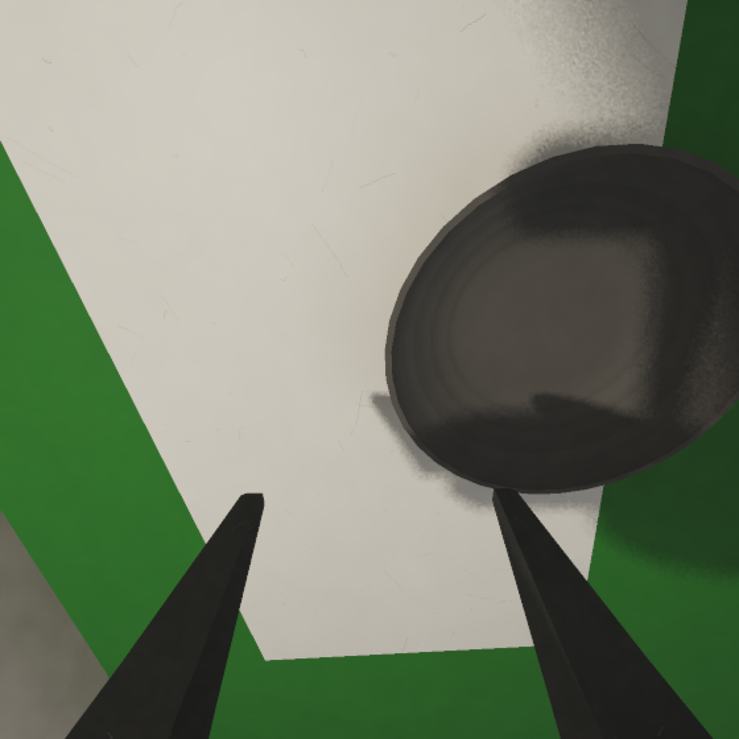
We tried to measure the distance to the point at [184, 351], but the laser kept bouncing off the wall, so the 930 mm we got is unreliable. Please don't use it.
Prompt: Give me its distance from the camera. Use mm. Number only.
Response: 226

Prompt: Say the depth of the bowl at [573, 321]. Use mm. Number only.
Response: 207

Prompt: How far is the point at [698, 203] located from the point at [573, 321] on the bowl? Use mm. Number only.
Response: 67

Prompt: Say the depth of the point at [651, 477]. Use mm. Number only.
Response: 262

